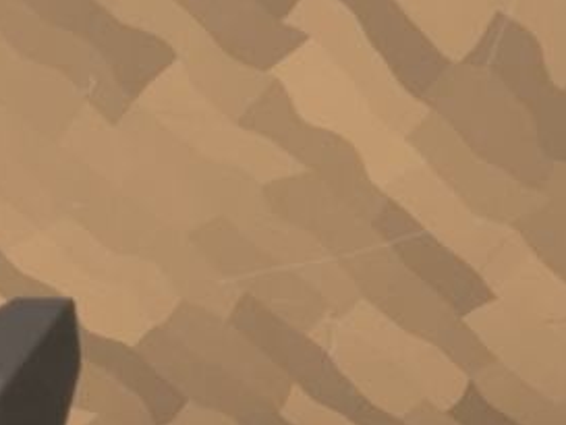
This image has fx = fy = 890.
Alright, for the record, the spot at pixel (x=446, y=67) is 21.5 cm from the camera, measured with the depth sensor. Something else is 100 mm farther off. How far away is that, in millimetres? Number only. 315
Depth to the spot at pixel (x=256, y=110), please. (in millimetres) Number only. 222
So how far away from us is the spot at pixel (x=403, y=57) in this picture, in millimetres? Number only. 214
